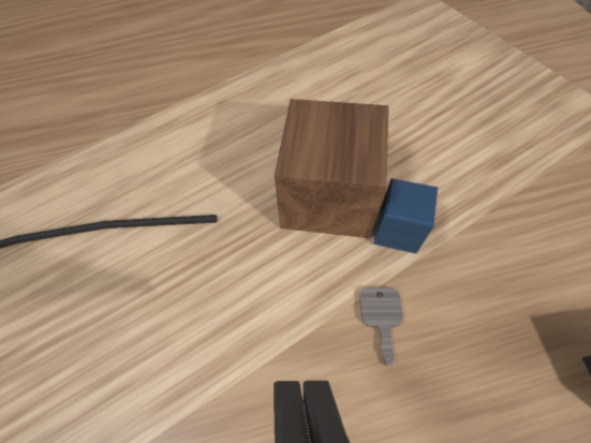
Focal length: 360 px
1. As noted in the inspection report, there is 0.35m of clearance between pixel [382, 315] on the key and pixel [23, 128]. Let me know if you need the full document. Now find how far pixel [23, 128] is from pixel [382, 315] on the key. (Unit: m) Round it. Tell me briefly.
It comes to 0.35m.
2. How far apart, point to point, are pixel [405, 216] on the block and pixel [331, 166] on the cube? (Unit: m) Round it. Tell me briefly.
Straight line: 0.05m.
